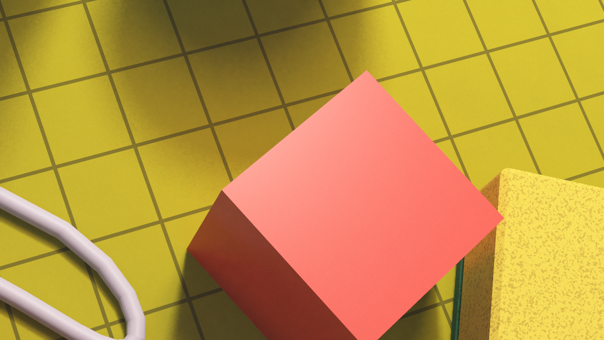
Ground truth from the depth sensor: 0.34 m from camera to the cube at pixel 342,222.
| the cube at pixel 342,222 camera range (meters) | 0.34 |
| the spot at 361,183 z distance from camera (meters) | 0.345 |
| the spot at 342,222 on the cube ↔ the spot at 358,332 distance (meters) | 0.03 |
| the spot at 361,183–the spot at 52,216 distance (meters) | 0.095 |
